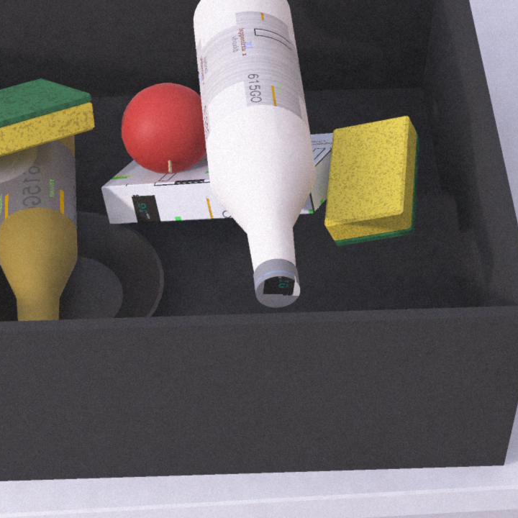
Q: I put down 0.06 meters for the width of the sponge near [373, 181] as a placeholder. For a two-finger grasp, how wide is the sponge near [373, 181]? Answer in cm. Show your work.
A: Depth: about 151.4 cm
Endpoints: (328, 178), (417, 183)
Size in the image = sqrt((417 - 328)^2 + (183 - 178)^2) = 89 px
Focal length: about 2050 px
True size = depth * size in the image / focal length = 151.4 * 89 / 2050 = 6.6 cm
